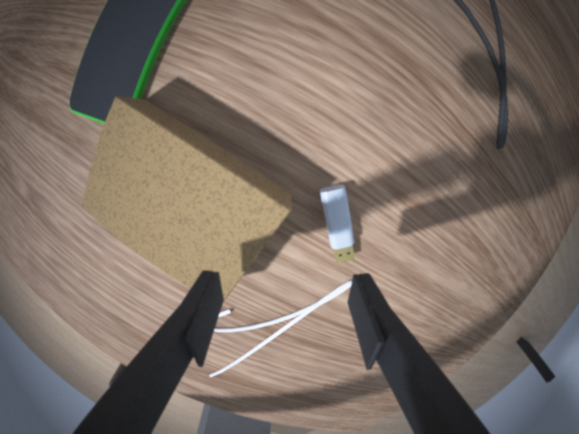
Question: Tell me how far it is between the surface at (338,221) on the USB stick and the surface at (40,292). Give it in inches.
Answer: 16.1

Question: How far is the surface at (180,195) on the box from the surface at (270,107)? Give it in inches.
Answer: 2.7

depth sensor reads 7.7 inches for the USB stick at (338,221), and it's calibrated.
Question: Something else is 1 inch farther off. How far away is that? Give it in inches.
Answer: 8.7

